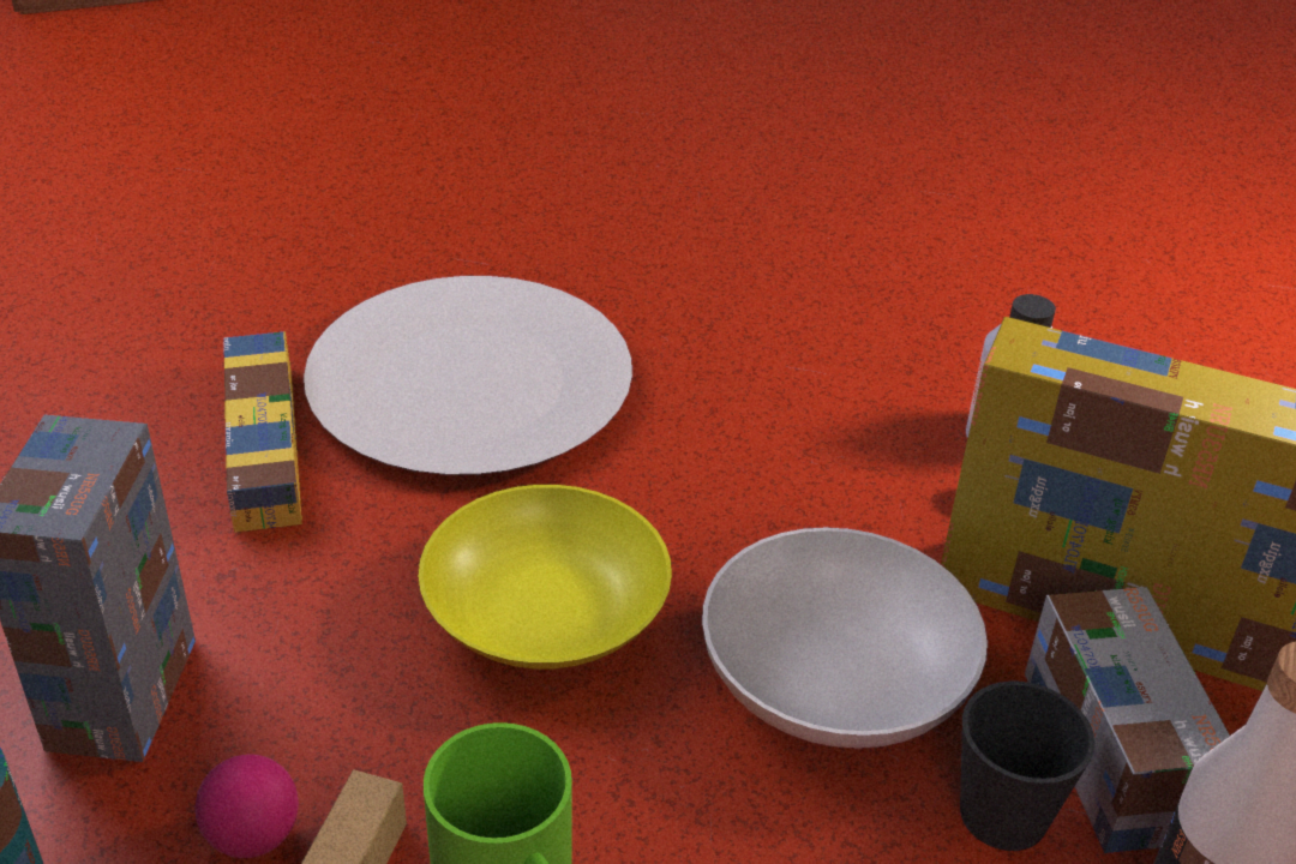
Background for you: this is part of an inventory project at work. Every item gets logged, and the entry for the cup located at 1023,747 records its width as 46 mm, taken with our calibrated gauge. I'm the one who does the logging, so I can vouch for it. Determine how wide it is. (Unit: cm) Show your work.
Actual span ≈ 4.6 cm (as stated)
There's nothing to calculate: the width is 4.6 cm.
